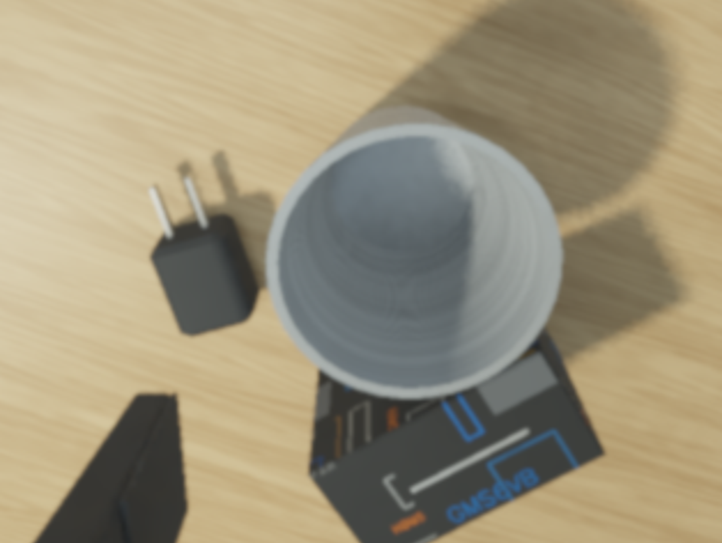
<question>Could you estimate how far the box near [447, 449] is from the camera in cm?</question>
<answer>About 25.6 centimeters from the camera.</answer>
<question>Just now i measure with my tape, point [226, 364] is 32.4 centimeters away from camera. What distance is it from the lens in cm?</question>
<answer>It's 32.4 centimeters away.</answer>
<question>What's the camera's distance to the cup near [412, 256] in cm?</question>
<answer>29.7 centimeters.</answer>
